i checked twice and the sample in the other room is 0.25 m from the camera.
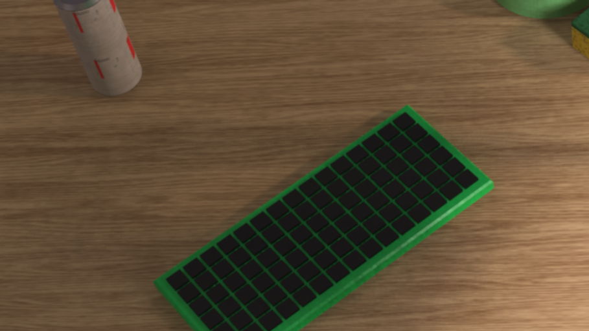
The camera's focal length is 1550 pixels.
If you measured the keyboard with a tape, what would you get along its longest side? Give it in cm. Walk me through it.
Distance from the camera ≈ 142.9 cm
Endpoints: (192, 330), (449, 142)
Size in the image = √((449 − 192)² + (330 − 142)²) = 318 px
Actual size = distance from the camera × size in the image ÷ focal length = 142.9 × 318 ÷ 1550 = 29.3 cm
